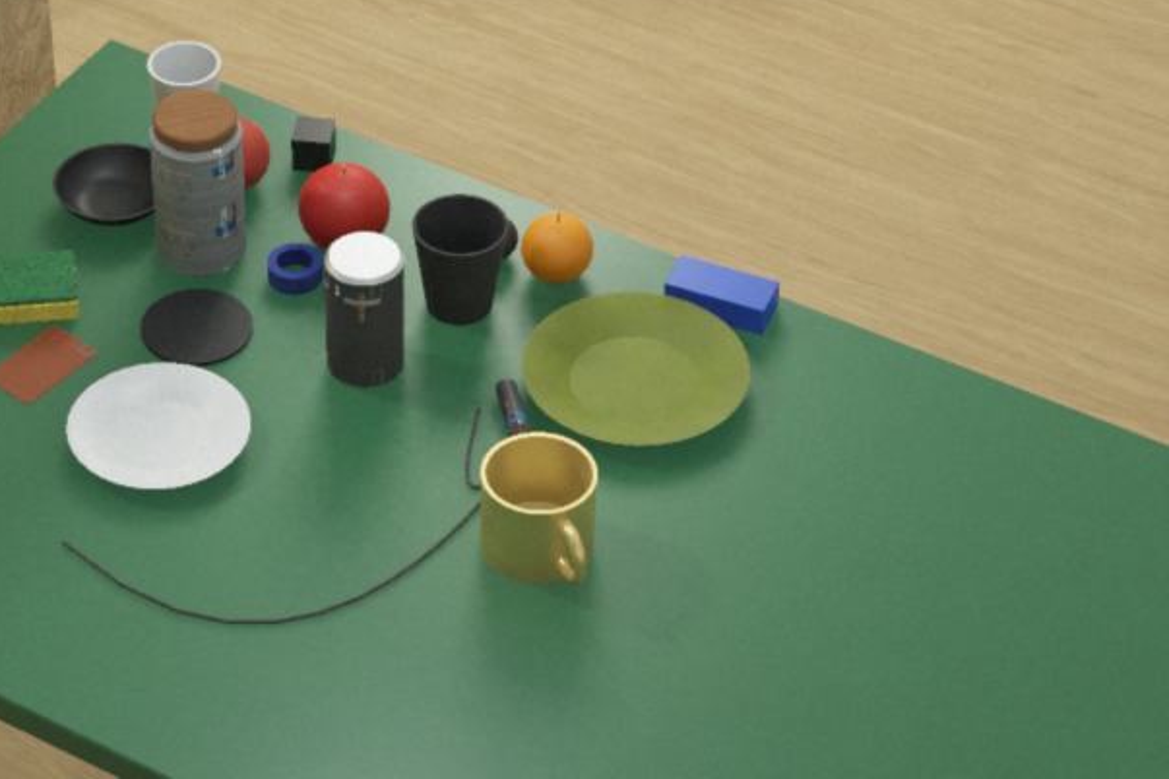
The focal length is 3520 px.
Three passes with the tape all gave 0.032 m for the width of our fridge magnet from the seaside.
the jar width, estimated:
0.08 m
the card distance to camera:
2.99 m
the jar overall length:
0.16 m
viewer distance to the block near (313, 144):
3.16 m
